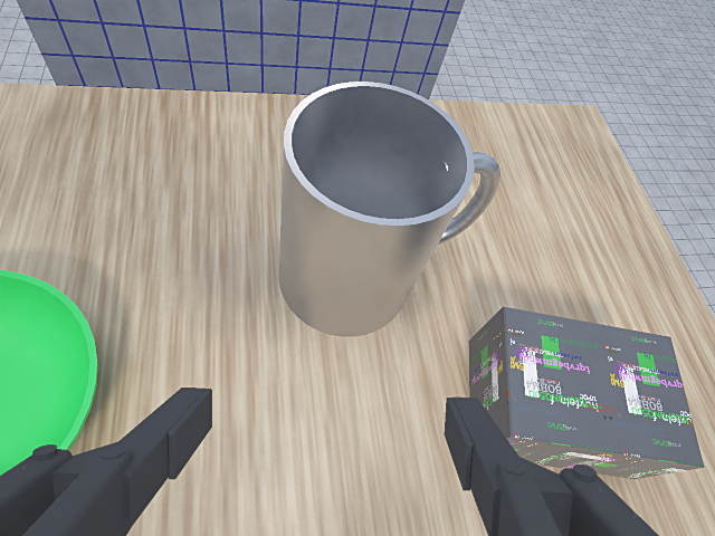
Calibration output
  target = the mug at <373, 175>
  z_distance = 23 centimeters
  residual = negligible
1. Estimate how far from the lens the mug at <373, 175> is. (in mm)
230 mm.
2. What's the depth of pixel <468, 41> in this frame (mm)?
1656 mm.
